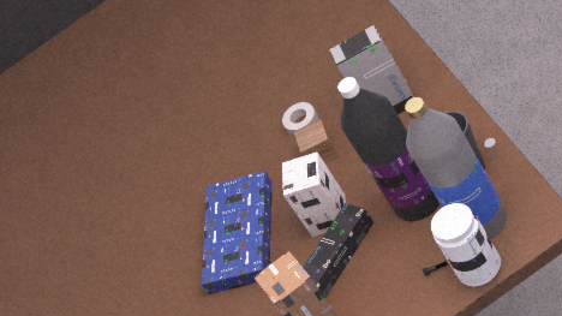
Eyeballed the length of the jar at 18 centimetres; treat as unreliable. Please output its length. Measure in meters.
Maybe 0.15 m.

